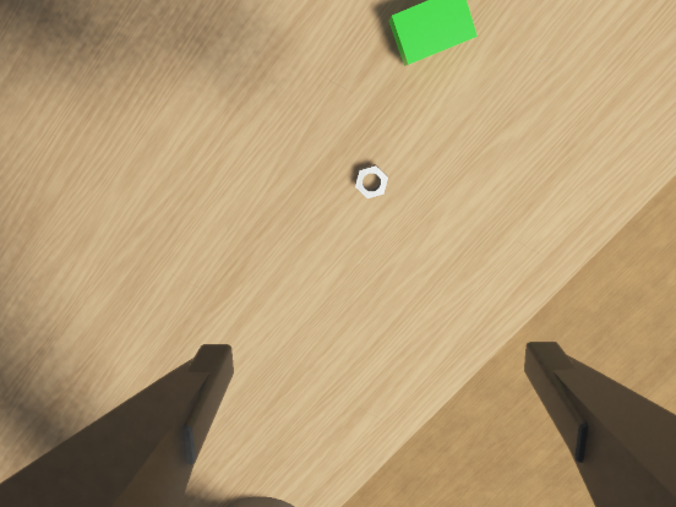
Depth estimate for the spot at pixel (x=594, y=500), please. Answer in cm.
10.1 cm.
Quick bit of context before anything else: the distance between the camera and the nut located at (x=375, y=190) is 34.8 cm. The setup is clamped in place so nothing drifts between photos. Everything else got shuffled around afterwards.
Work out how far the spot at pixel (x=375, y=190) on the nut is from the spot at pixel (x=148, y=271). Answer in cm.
17.1 cm.
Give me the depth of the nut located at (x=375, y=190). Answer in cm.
34.8 cm.
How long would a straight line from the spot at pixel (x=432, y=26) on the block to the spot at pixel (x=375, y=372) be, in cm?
24.4 cm.
